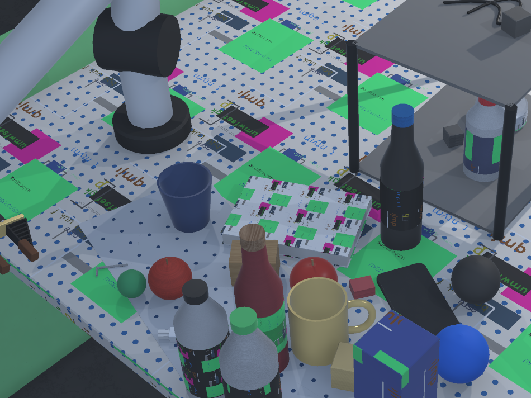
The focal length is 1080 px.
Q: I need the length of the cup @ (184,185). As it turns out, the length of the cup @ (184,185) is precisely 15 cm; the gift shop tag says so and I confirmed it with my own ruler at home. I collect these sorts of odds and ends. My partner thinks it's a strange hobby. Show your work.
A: Physical size ≈ 15.0 cm (from the question)
Answer: 15.0 cm
